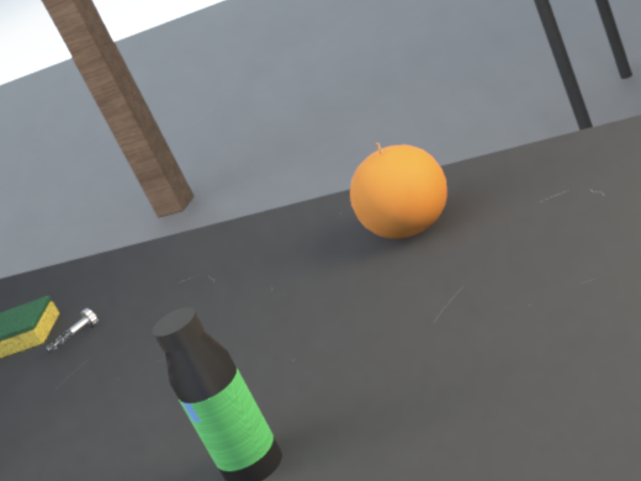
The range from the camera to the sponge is 106 centimeters.
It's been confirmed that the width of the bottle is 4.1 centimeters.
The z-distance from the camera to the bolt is 103.6 centimeters.
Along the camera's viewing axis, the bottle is 68.2 centimeters out.
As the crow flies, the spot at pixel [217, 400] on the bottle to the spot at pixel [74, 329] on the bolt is 38.4 centimeters.
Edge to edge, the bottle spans 4.1 centimeters.
